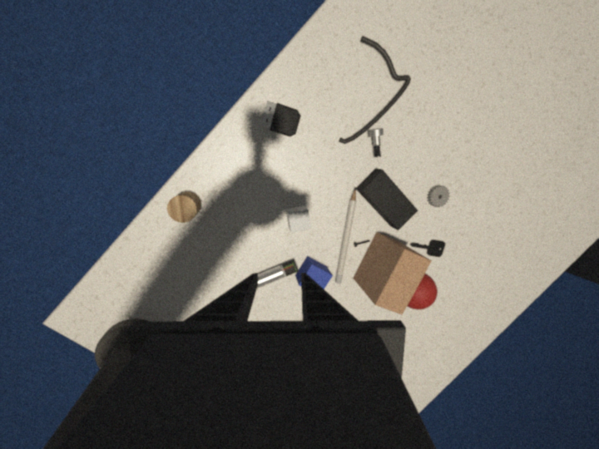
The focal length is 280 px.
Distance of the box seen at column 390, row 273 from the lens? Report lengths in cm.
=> Estimated at 35 cm.
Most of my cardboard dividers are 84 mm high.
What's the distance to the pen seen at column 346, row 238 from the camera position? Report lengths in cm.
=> I'd estimate 40.5 cm.
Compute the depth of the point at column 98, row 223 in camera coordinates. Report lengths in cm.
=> Estimated at 100.2 cm.
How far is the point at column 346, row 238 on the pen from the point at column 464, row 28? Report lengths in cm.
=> It comes to 31.6 cm.
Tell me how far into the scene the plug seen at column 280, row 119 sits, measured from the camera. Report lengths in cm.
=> Looks like 35.4 cm.
